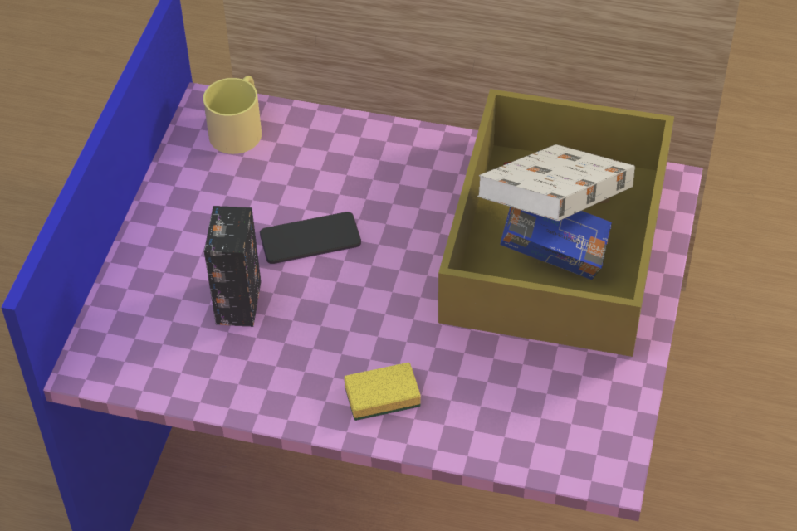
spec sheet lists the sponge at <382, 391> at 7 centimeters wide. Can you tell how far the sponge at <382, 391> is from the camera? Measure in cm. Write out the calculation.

Real size ≈ 7.0 cm (from the question)
Opposite edges: (377, 368), (387, 413)
Size in pixels = √((387 - 377)² + (413 - 368)²) = 46 px
Focal length ≈ 1650 px
Depth = focal length × real size / size in pixels = 1650 × 7.0 / 46 = 251.1 cm
